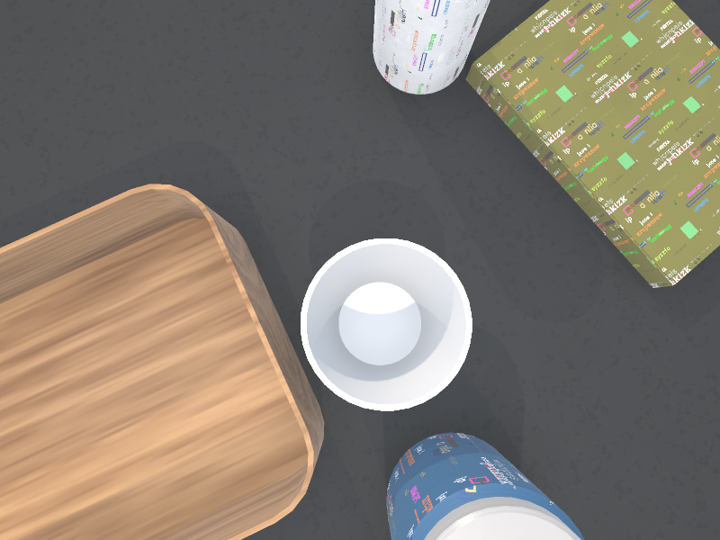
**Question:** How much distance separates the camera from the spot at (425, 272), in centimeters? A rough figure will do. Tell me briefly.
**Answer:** Around 29 centimeters.

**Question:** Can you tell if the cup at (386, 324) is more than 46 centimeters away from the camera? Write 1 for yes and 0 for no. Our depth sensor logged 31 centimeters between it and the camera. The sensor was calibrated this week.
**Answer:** 0.

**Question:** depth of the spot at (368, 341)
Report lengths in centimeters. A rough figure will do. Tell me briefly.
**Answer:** It's 31 centimeters away.

